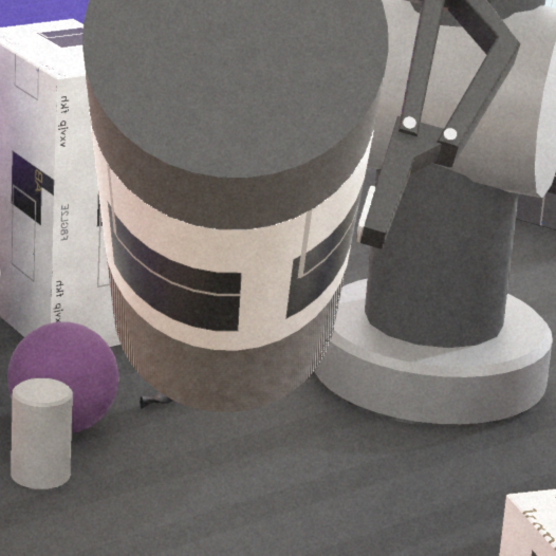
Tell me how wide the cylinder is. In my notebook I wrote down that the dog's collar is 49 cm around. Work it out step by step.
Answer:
Depth: about 95.5 cm
Opposite edges: (12, 433), (70, 435)
Size in pixels = sqrt((70 - 12)^2 + (435 - 433)^2) = 58 px
Focal length: about 1990 px
Real size = depth * size in pixels / focal length = 95.5 * 58 / 1990 = 2.8 cm
